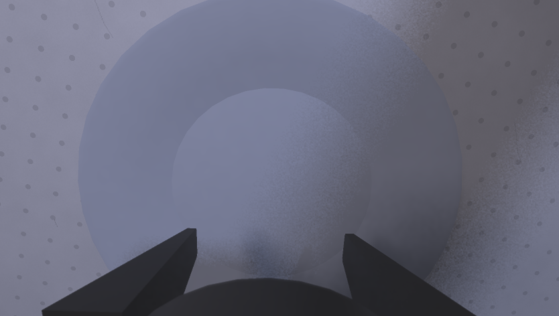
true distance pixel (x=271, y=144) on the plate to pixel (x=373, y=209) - 8 centimeters
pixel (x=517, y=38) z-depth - 17.6 centimeters
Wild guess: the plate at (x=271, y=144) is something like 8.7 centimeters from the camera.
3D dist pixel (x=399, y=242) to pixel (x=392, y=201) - 2.8 centimeters
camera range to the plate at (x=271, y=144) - 18.6 centimeters
